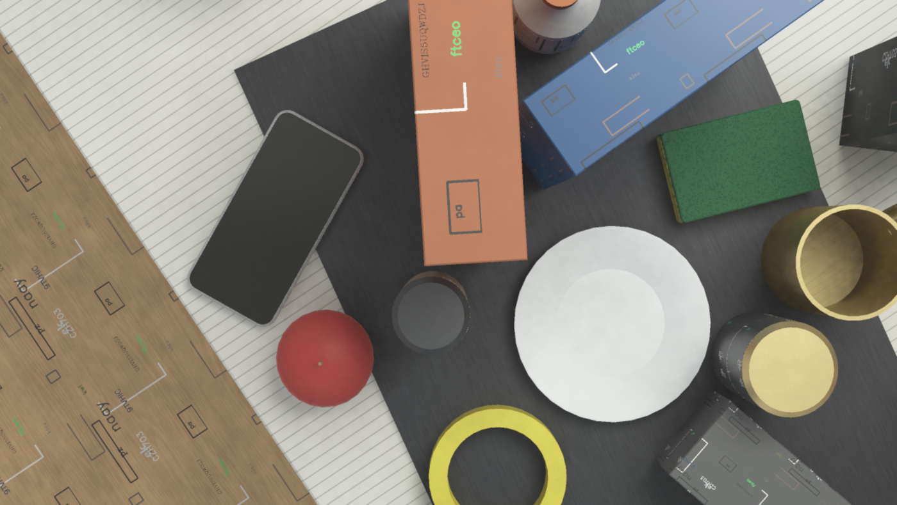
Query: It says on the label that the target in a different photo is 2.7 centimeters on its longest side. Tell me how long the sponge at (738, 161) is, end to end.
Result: 11 centimeters
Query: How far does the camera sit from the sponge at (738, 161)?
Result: 106 centimeters
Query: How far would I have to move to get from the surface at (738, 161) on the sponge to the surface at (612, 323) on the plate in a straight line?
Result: 15.5 centimeters
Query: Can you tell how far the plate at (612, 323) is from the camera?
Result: 108.5 centimeters
